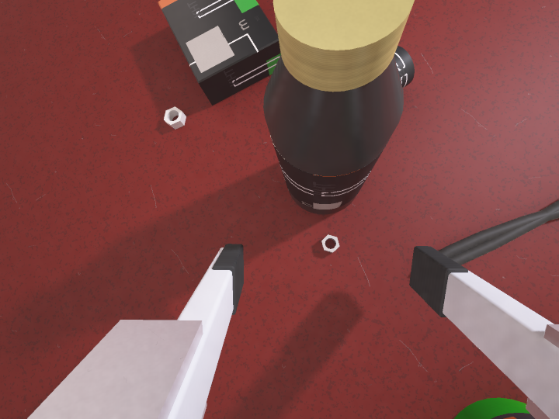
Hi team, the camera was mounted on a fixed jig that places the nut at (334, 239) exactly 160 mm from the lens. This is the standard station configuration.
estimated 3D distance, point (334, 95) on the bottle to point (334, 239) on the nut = 105 mm
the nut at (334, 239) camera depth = 160 mm
